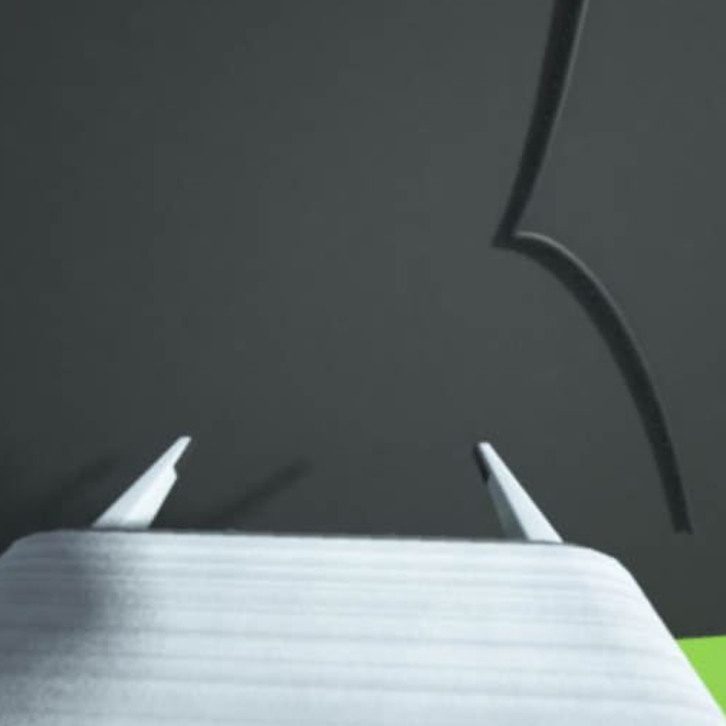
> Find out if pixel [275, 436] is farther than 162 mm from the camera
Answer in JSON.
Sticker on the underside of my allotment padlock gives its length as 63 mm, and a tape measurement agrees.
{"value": true}
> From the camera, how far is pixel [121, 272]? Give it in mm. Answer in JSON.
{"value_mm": 145}
